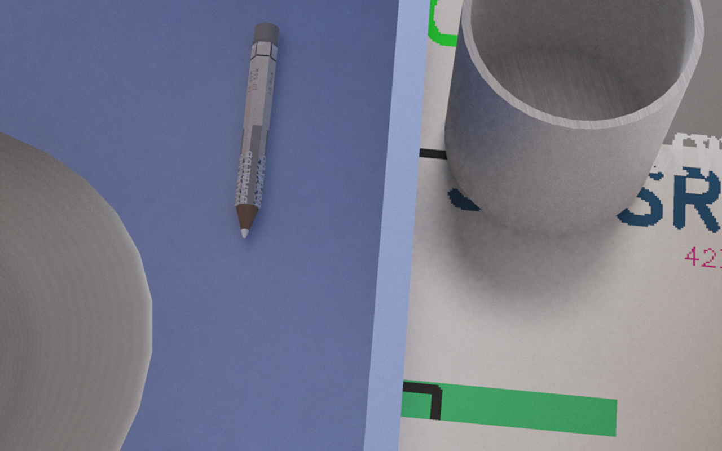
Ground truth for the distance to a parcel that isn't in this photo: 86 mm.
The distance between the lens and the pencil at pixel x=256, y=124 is 609 mm.
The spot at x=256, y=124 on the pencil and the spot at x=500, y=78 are 96 mm apart.
